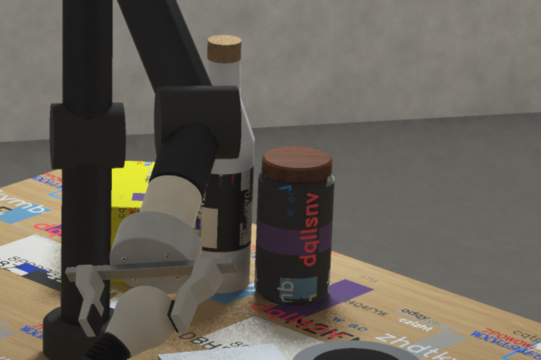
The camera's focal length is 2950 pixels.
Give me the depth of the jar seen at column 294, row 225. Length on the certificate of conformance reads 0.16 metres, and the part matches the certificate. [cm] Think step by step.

Actual size ≈ 16.0 cm (as stated)
Endpoints: (291, 305), (297, 146)
Apparent size = √((297 − 291)² + (305 − 146)²) = 159 px
Depth = focal length × actual size / apparent size = 2950 × 16.0 / 159 = 296.9 cm
